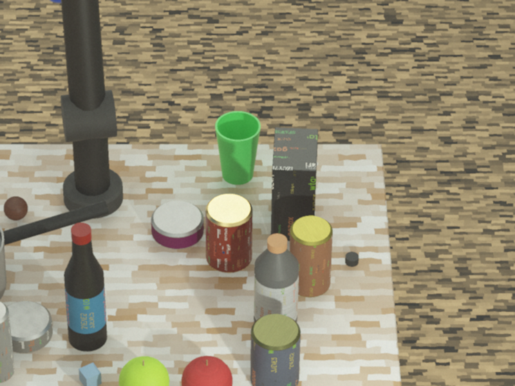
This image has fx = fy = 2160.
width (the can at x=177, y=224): 8 cm
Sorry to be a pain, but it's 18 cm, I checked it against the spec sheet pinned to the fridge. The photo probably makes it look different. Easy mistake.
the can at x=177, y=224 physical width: 18 cm
